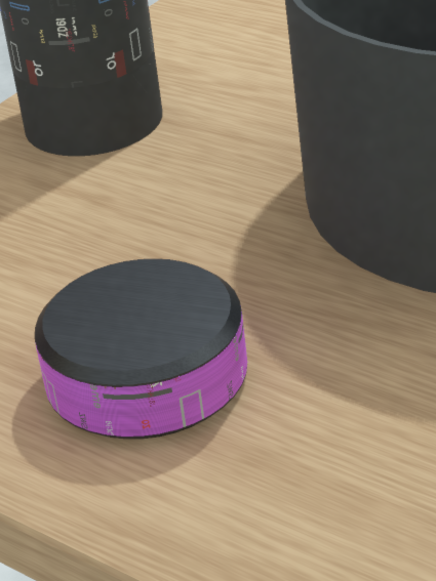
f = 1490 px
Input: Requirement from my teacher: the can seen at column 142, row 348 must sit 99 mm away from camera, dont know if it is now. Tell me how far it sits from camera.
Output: Close to 583 mm.
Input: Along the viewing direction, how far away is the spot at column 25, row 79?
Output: Maybe 774 mm.
